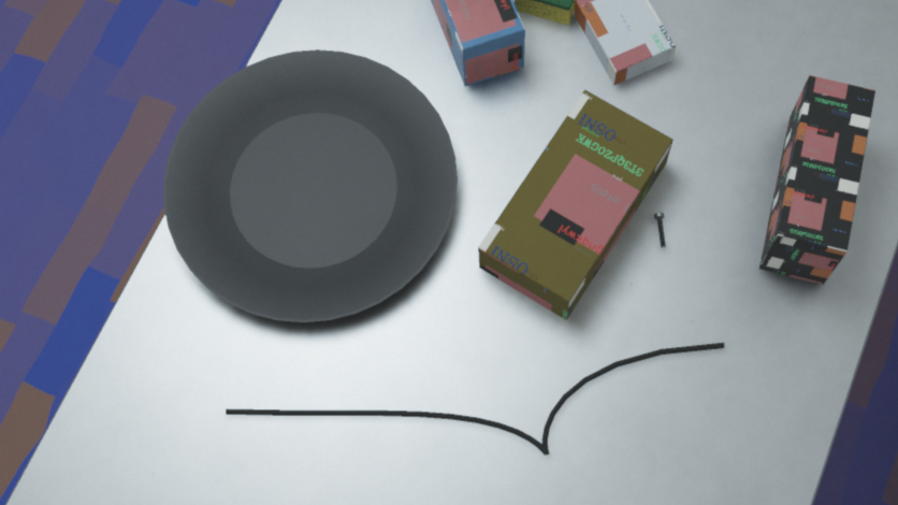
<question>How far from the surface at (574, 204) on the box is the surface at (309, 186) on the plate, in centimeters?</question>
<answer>24.7 cm</answer>
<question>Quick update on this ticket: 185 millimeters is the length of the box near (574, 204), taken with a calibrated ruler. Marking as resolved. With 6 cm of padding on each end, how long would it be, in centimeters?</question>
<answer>30.5 cm</answer>
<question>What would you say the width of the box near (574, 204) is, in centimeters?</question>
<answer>9.6 cm</answer>
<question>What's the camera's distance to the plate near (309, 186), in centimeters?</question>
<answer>124.1 cm</answer>
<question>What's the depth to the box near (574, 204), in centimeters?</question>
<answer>118 cm</answer>
